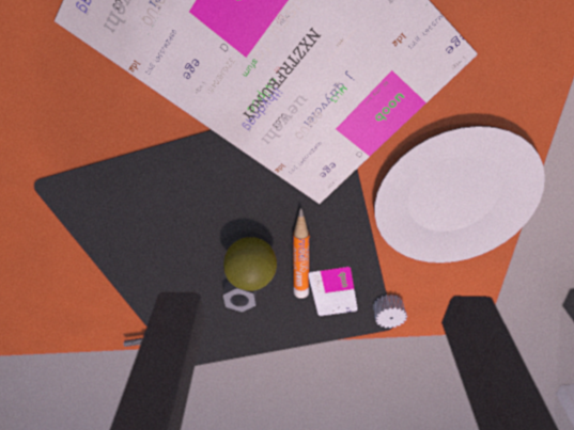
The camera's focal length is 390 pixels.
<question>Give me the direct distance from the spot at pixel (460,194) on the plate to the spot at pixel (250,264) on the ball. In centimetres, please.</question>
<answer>Roughly 24.2 centimeters.</answer>
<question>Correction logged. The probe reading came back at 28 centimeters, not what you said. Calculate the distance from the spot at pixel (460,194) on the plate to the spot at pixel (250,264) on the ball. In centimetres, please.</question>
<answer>Straight line: 28 centimeters.</answer>
